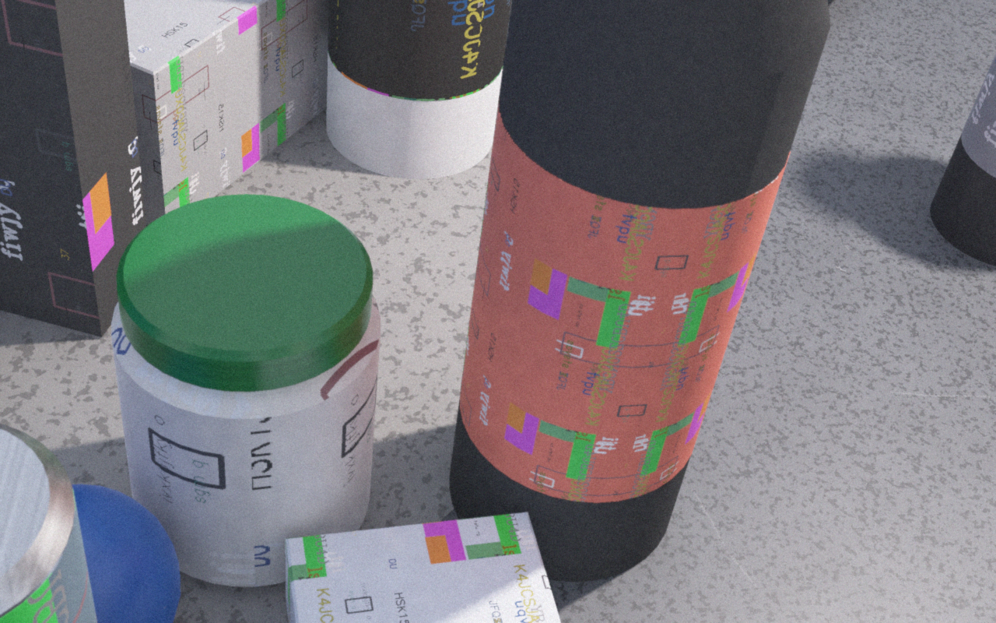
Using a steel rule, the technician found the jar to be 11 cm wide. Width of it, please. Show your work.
Actual size ≈ 11.0 cm, as given
No estimate is needed, so the answer is 11.0 cm.
